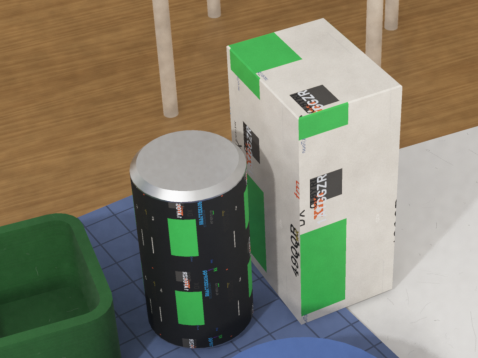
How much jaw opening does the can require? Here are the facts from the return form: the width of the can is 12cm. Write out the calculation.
True span ≈ 12.0 cm (given)
No estimate is needed, so the answer is 12.0 cm.
